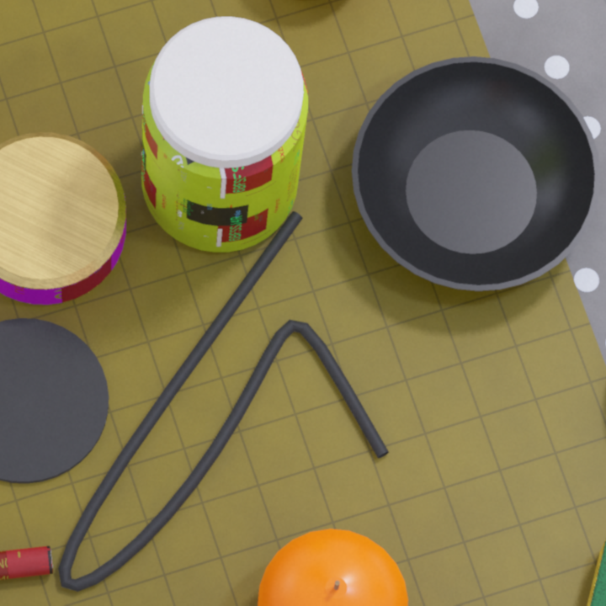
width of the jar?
~0.3ft
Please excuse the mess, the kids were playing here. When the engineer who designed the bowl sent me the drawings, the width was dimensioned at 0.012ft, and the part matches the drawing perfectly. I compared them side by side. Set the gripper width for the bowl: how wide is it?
I think there's been a mix-up: it looks like 0.4ft, not 0.012ft.
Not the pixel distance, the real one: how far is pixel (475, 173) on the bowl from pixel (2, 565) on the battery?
~1.1ft
